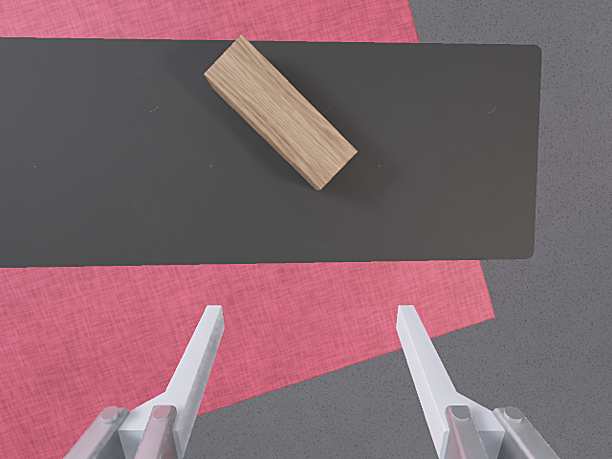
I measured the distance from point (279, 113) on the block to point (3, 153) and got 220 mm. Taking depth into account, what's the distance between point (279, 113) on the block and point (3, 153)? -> 220 mm.
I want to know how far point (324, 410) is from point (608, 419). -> 881 mm.
